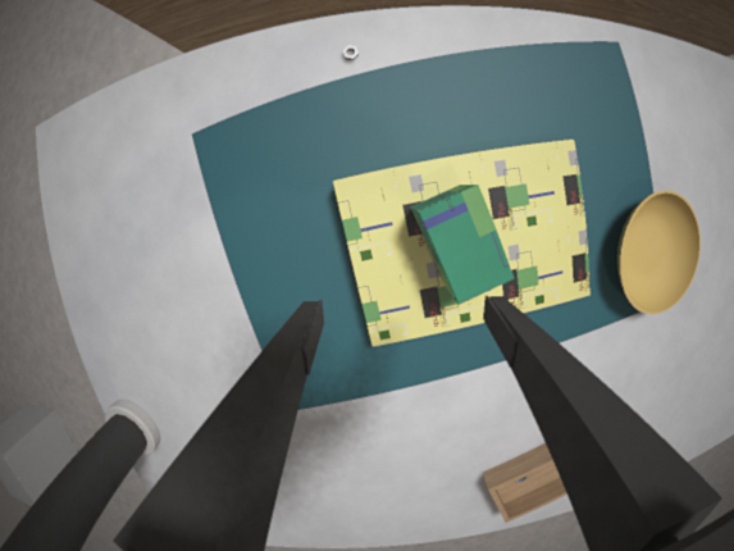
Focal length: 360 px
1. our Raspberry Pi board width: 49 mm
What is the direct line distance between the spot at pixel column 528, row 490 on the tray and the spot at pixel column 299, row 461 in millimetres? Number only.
332
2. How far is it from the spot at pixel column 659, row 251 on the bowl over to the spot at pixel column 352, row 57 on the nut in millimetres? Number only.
404
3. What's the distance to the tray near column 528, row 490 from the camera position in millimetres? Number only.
418
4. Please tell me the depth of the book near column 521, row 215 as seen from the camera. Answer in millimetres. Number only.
295
